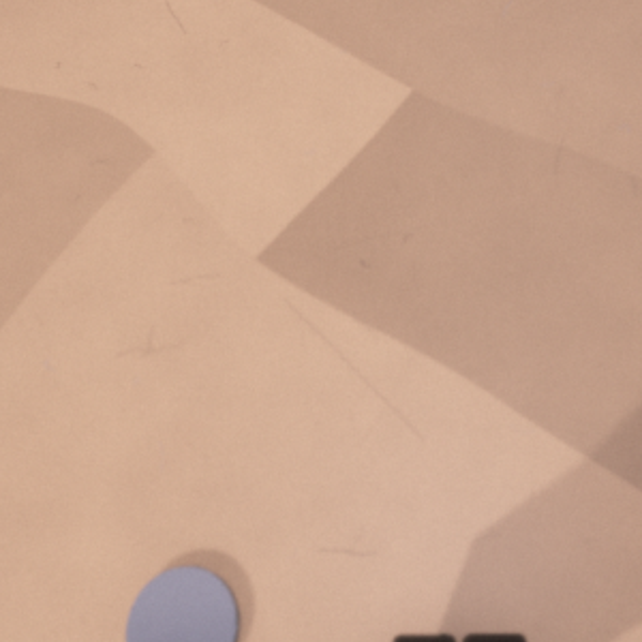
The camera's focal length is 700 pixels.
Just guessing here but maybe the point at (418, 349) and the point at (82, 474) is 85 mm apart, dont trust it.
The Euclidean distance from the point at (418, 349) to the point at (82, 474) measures 68 mm.
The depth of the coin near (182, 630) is 123 mm.
